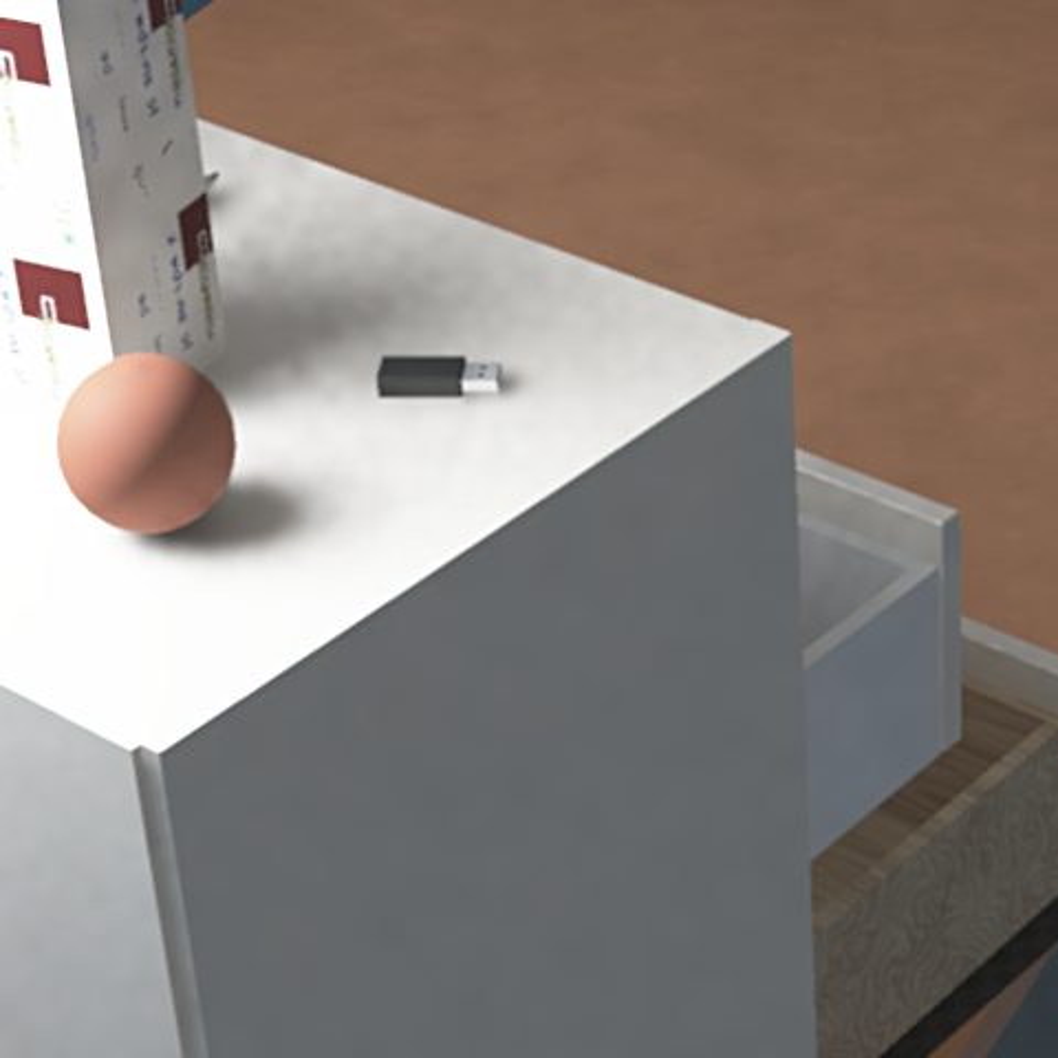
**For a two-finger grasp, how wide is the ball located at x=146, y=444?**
about 5.5 centimeters

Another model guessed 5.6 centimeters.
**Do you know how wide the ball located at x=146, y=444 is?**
about 5.5 centimeters

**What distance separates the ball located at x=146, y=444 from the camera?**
about 106.7 centimeters

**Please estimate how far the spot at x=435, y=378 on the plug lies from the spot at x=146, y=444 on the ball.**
about 12.7 centimeters

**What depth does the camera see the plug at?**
about 116.1 centimeters

